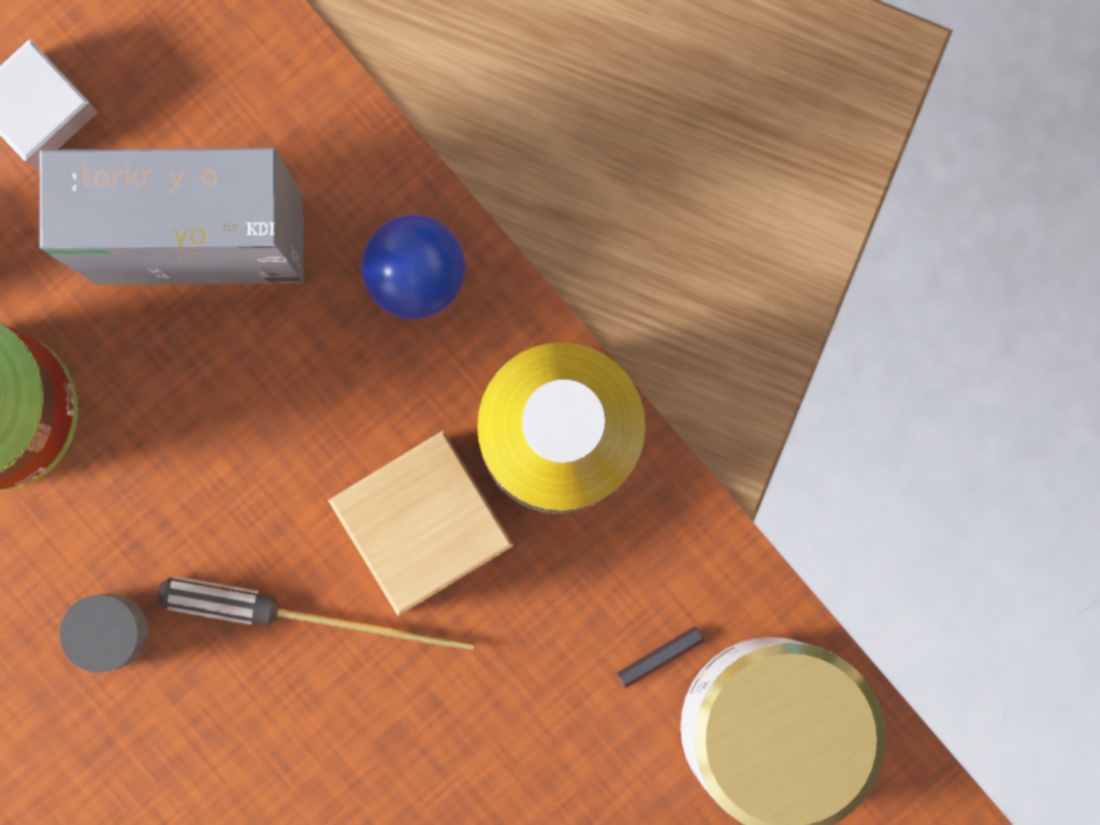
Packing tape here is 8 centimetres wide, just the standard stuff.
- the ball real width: 4 centimetres.
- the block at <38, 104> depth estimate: 144 centimetres.
